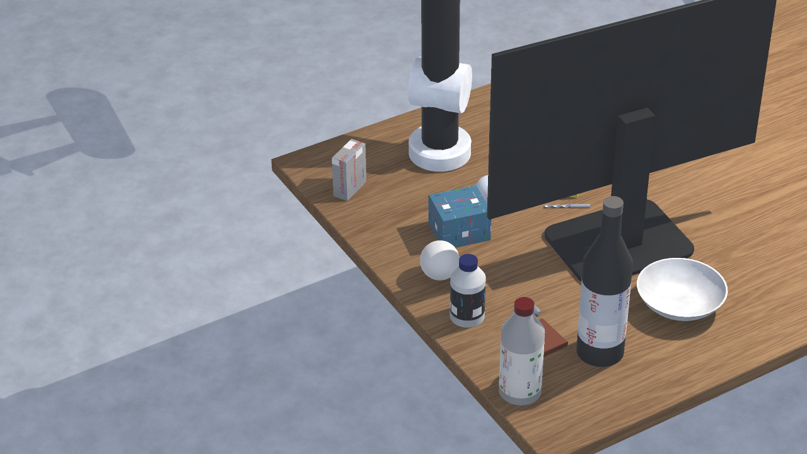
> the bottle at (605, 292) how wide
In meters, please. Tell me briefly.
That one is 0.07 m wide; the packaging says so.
0.07 m wide.
